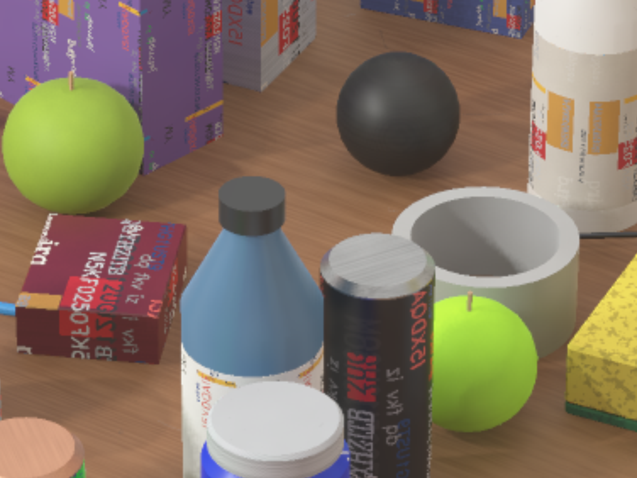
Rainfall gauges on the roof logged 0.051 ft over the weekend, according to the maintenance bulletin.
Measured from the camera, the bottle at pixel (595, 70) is 6.8 ft away.
